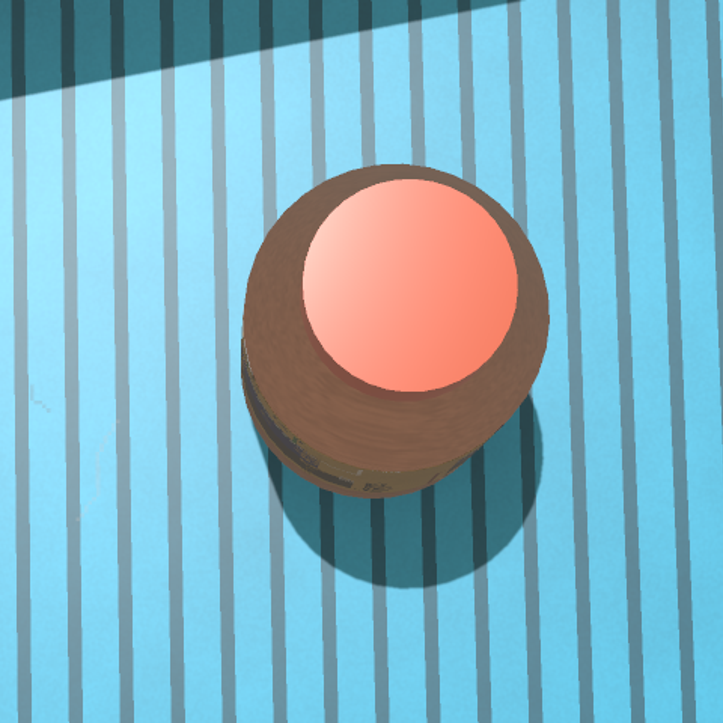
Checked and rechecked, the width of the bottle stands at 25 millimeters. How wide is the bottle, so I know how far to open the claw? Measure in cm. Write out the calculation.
Actual size = 2.5 cm (as stated)
So the width is 2.5 cm.
